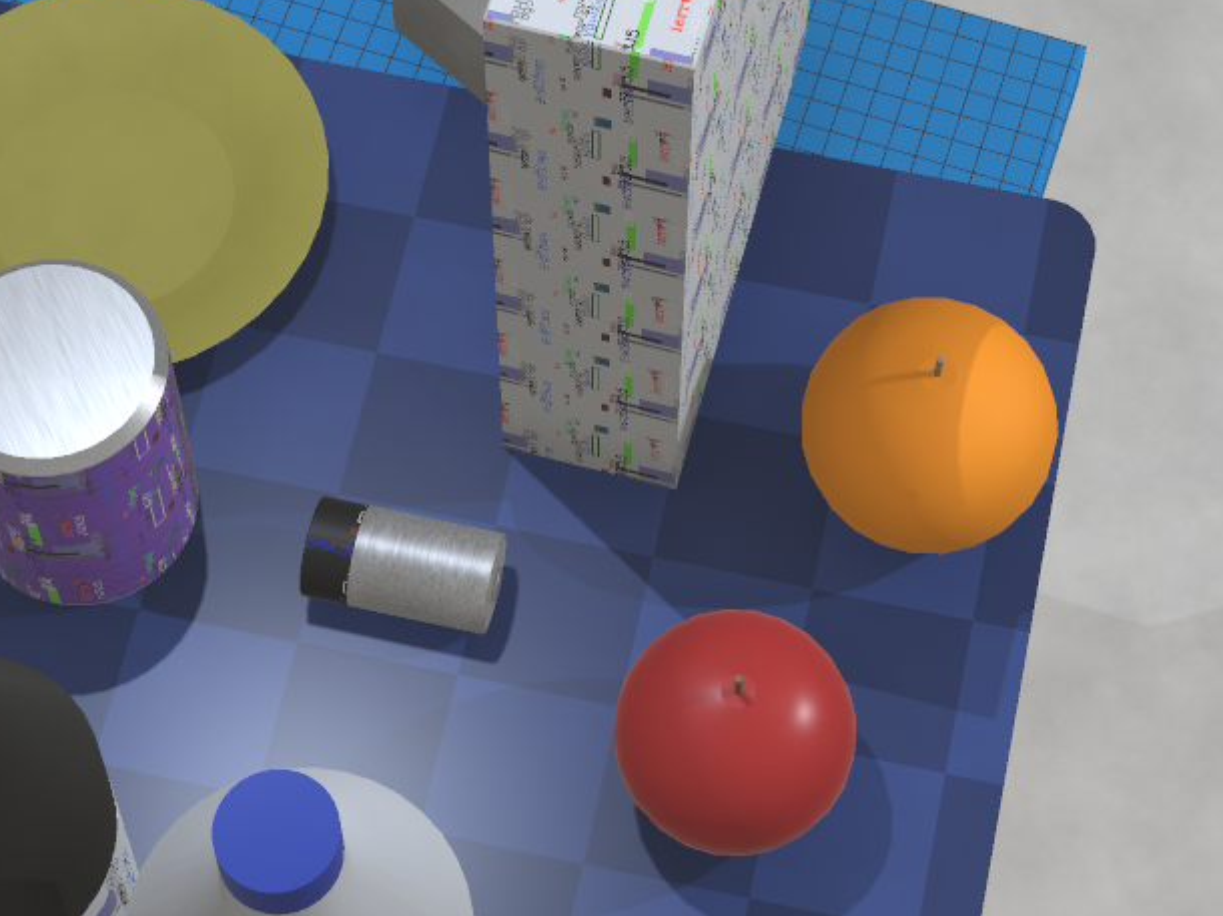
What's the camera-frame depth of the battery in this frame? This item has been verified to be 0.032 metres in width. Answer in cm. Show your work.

Real span = 3.2 cm (as stated)
Opposite edges: (392, 614), (413, 516)
Apparent span = sqrt((413 - 392)**2 + (614 - 516)**2) = 100 px
Focal length ~ 3850 px
Distance = focal length * real span / apparent span = 3850 * 3.2 / 100 = 123.2 cm
